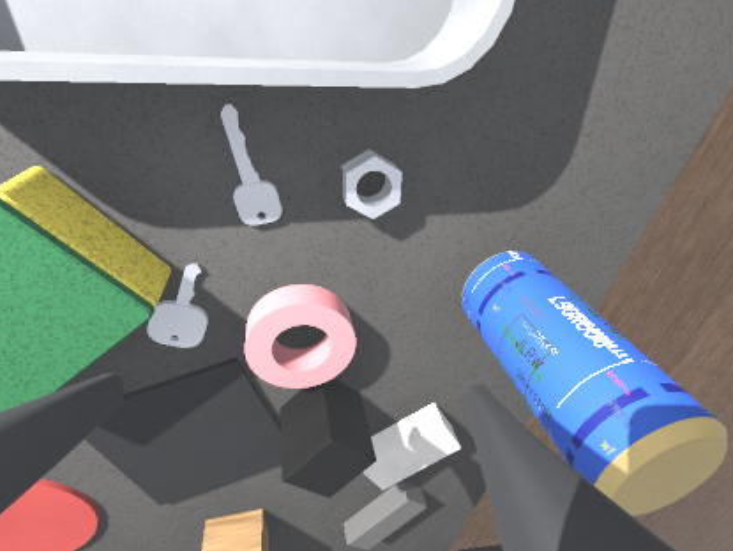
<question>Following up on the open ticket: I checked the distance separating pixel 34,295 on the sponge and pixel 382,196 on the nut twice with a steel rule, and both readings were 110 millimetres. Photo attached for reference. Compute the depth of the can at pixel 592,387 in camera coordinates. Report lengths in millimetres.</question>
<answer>112 millimetres</answer>
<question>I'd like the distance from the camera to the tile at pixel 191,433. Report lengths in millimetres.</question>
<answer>195 millimetres</answer>
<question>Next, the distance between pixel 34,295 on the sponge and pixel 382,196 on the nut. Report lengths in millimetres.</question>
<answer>110 millimetres</answer>
